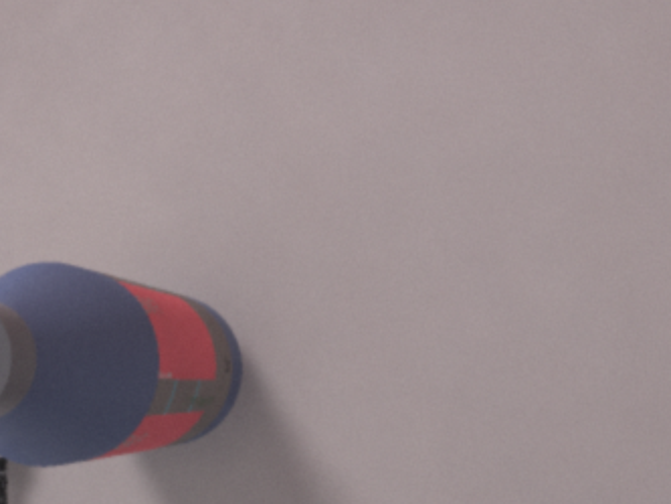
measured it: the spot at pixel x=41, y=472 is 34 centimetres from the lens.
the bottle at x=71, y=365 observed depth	22 centimetres
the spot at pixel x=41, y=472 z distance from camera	34 centimetres
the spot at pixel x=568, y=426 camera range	31 centimetres
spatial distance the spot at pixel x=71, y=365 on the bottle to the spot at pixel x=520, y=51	18 centimetres
